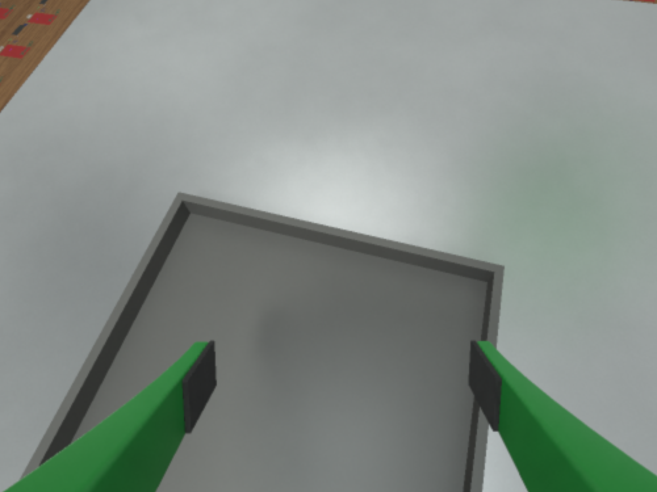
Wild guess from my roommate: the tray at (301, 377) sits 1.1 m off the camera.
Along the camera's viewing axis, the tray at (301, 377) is 0.167 m out.
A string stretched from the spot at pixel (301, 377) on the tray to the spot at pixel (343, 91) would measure 0.152 m.
